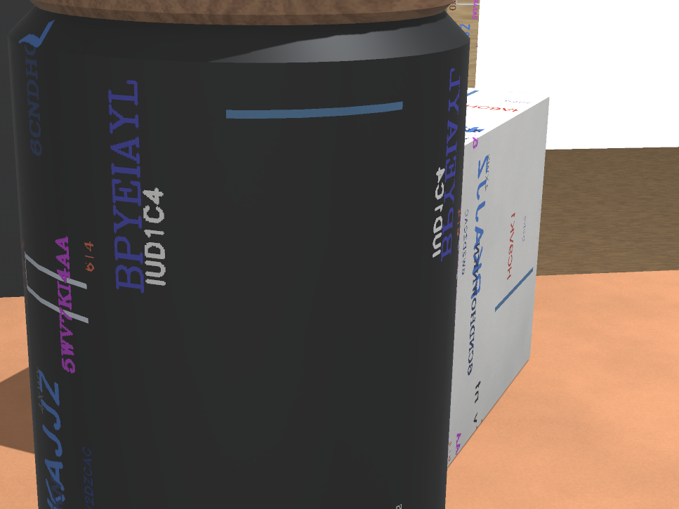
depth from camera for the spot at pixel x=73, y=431 204 mm
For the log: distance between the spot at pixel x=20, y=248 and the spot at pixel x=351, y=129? 1773 mm
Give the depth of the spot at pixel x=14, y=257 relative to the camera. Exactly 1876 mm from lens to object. 1876 mm
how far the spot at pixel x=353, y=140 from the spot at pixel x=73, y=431 75 mm
